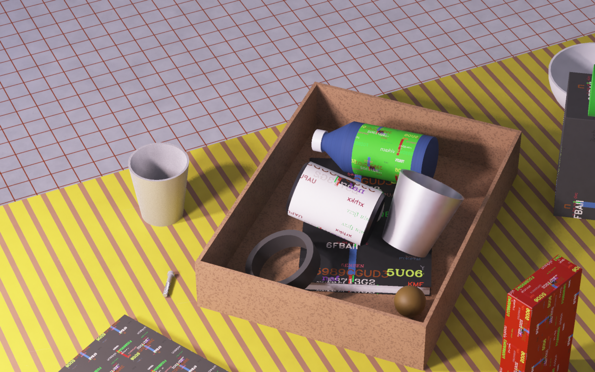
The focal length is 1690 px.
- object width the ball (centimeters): 4
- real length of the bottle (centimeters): 17
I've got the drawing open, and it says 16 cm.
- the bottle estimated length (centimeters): 16
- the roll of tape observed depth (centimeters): 201
